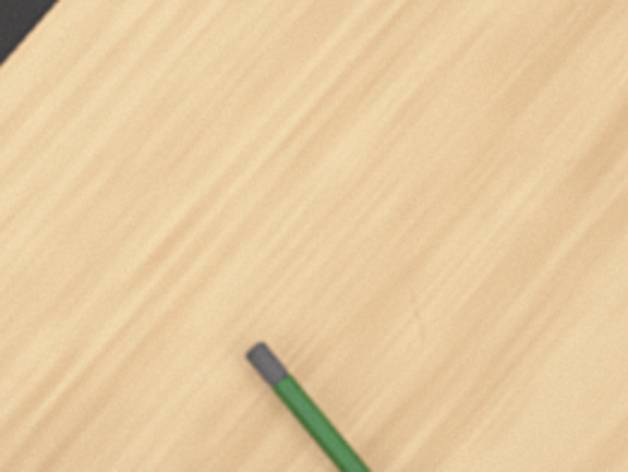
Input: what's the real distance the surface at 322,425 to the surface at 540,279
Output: Between the surface at 322,425 and the surface at 540,279, the distance is 0.08 m.
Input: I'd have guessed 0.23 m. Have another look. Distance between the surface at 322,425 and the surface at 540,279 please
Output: The surface at 322,425 and the surface at 540,279 are 0.08 m apart.
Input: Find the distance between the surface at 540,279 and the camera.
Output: The surface at 540,279 has a depth from the camera of 0.31 m.
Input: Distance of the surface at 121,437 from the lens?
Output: The surface at 121,437 is at a depth of 0.29 m.
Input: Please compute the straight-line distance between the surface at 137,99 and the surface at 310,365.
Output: The straight-line distance between the surface at 137,99 and the surface at 310,365 is 0.09 m.
